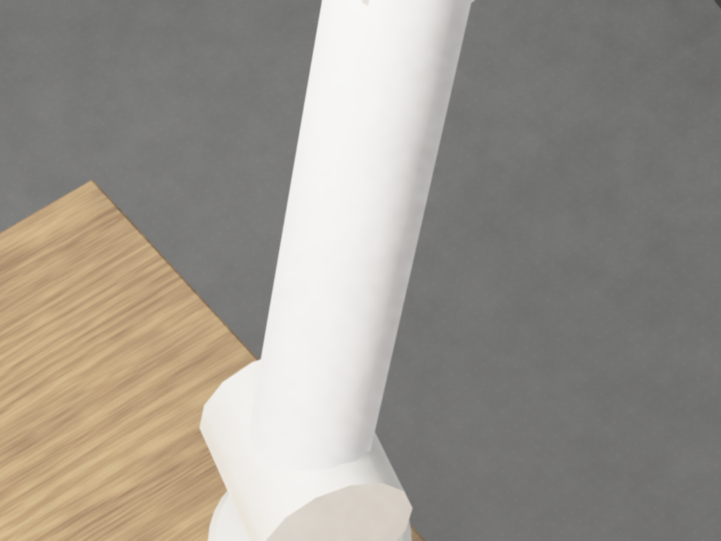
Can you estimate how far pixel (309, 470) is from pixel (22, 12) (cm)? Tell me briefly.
Around 138.6 centimetres.
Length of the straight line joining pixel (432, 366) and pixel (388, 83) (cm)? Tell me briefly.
It comes to 124.9 centimetres.
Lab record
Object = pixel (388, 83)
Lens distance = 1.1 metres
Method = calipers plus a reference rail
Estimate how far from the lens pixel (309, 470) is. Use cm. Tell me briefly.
The camera is 128.5 centimetres from pixel (309, 470).
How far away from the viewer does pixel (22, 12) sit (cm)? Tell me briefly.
It's 257 centimetres away.
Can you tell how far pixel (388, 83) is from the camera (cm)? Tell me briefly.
Depth: 110 centimetres.
